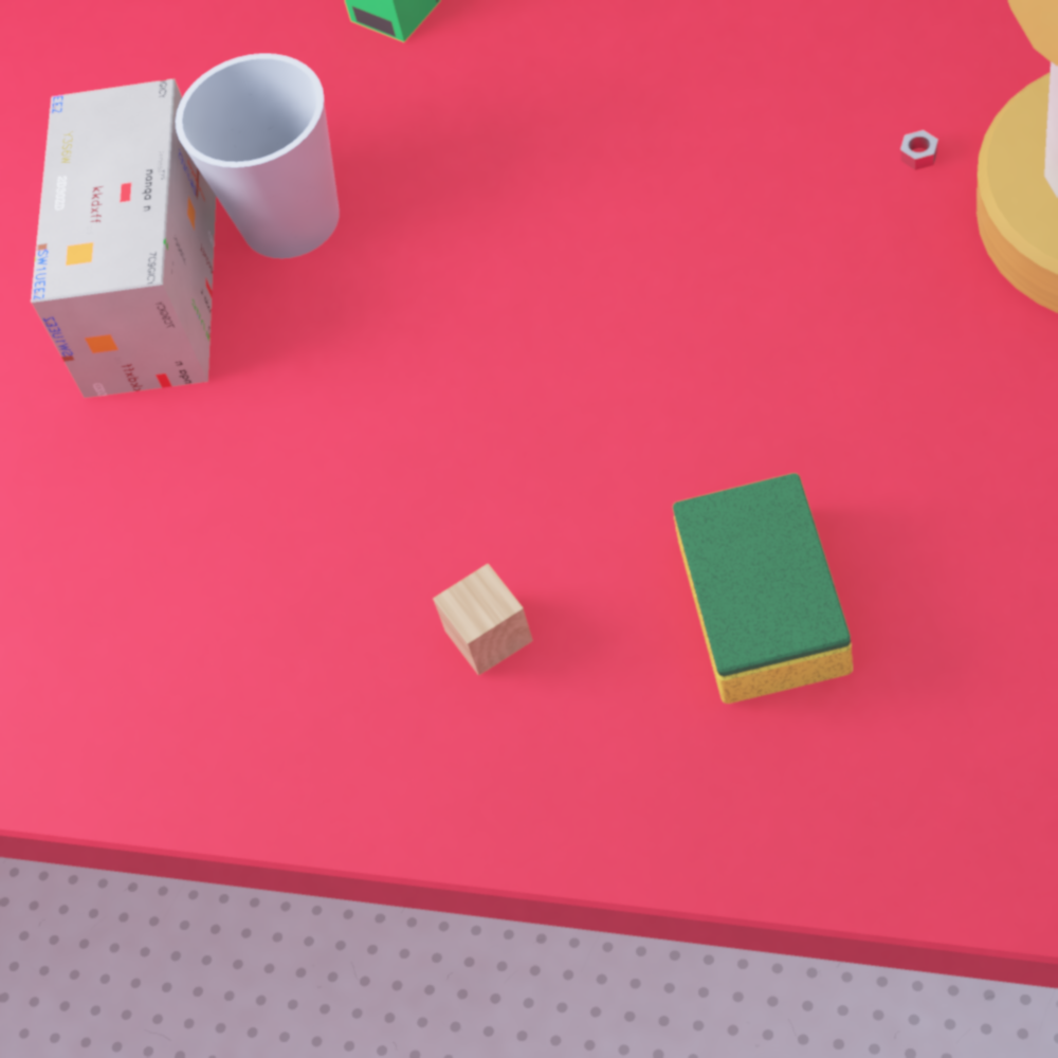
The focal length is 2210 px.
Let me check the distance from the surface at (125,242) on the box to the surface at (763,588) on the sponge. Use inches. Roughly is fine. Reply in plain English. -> Estimated: 13 inches.
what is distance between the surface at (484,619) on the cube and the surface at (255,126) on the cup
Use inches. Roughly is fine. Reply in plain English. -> It's about 12 inches.
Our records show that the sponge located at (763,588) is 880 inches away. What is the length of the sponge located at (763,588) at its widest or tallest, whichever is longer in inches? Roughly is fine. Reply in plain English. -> Maybe 4 inches.
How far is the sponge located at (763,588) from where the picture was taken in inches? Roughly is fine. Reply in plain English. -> About 36 inches, going by the photo. Is 880 inches a typo?
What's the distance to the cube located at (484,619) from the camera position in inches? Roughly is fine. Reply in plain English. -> It's 37 inches away.
